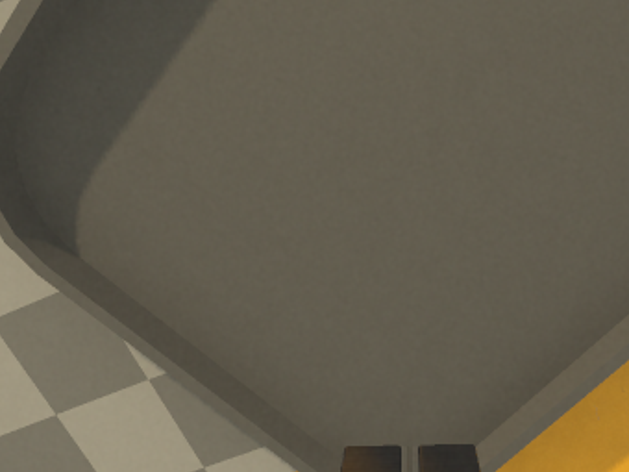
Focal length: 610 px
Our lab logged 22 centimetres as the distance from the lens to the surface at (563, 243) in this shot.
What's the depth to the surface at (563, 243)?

22 centimetres

